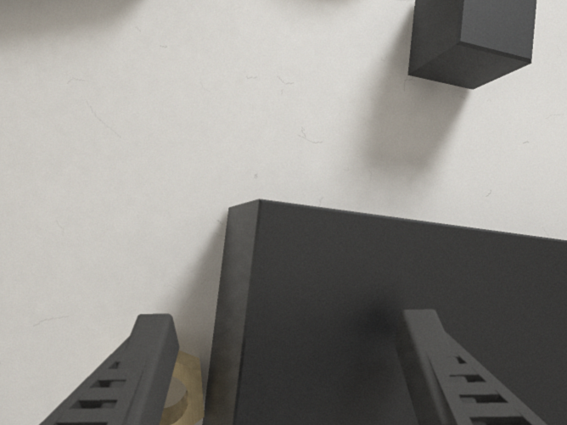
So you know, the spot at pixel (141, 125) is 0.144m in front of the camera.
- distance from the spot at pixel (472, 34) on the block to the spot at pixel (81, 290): 0.163m
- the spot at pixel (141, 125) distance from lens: 0.144m
